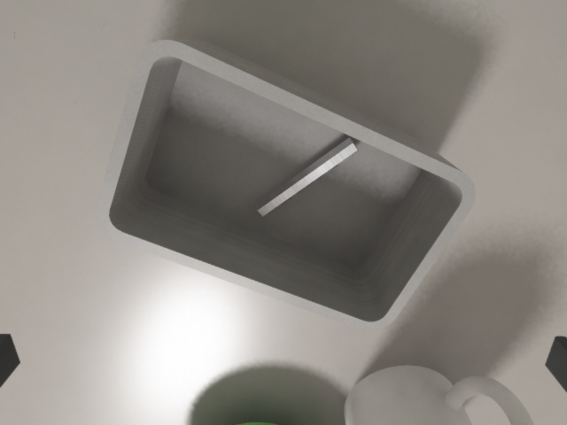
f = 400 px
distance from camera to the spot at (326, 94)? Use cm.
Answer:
About 18.9 cm
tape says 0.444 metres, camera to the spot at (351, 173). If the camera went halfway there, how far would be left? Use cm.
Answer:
22.2 cm
